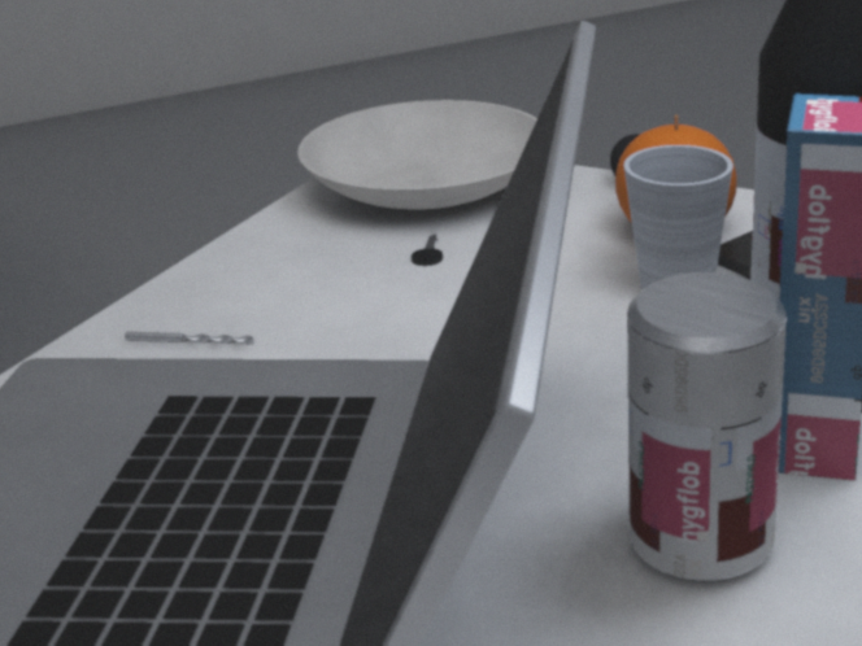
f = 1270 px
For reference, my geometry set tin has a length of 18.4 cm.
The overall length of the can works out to 13.2 cm.
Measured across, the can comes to 6.3 cm.
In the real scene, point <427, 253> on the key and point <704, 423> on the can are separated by 37.7 cm, point to point.
